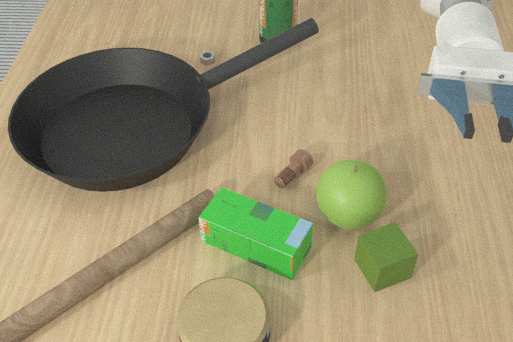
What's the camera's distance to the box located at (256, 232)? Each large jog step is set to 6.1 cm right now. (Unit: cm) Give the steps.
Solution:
Actual span ≈ 11.3 cm
Edges: (205, 209), (306, 253)
Span in the image = √((306 − 205)² + (253 − 209)²) = 110 px
Focal length ≈ 610 px
Distance from the camera = focal length × actual span / span in the image = 610 × 11.3 / 110 = 62.7 cm
